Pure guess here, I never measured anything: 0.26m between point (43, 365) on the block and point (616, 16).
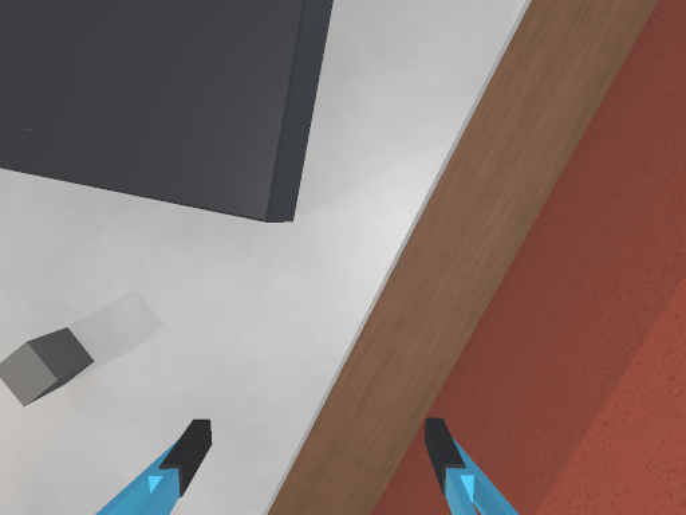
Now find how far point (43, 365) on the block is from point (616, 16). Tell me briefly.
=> It's about 1.009m.
